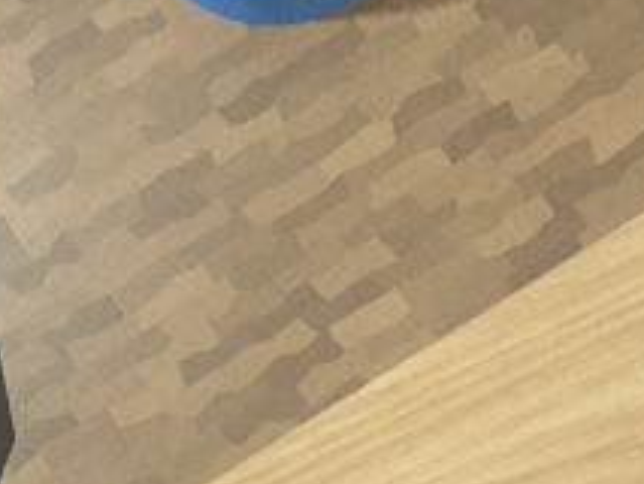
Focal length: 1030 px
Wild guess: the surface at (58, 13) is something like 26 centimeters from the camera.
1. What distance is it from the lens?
Somewhere near 35 centimeters.
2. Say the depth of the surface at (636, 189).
32.9 centimeters from the camera.
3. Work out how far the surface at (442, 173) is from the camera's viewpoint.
33.6 centimeters or so.
